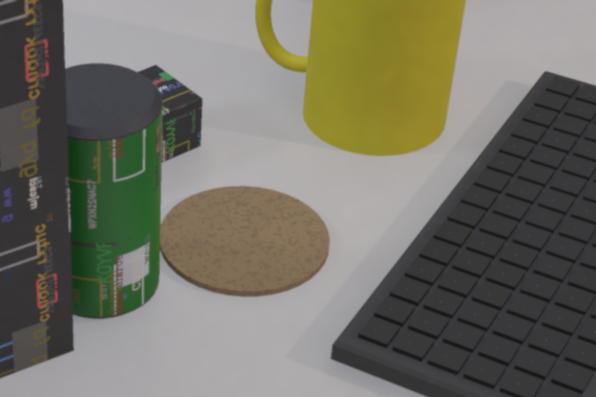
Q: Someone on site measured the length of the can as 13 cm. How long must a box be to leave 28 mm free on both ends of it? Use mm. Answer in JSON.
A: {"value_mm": 186}
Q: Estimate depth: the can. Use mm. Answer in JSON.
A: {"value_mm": 759}
